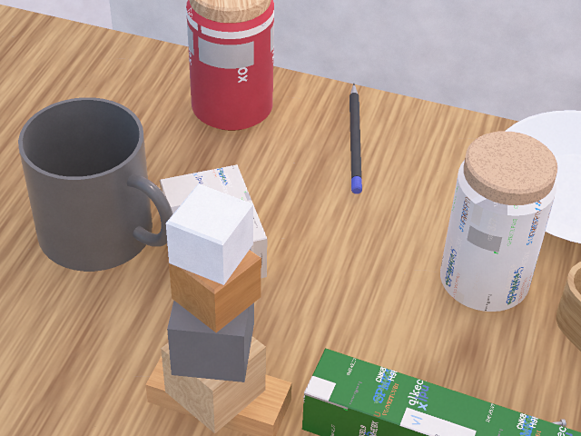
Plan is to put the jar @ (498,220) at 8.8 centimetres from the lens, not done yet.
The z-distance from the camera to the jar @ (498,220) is 74.1 centimetres.
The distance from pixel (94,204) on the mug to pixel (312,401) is 21.6 centimetres.
